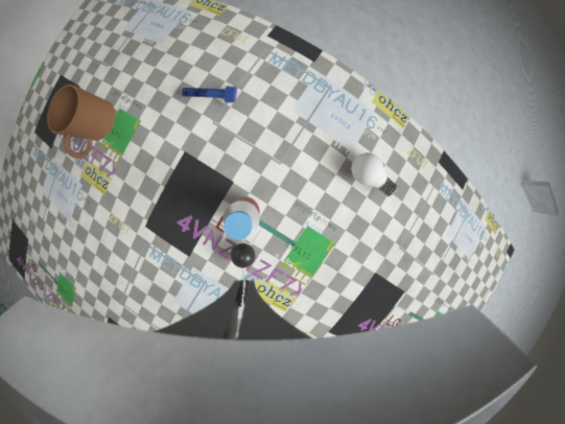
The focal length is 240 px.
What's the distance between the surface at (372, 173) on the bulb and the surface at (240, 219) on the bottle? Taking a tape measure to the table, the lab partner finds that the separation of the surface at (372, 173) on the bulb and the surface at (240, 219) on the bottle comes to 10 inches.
10 inches
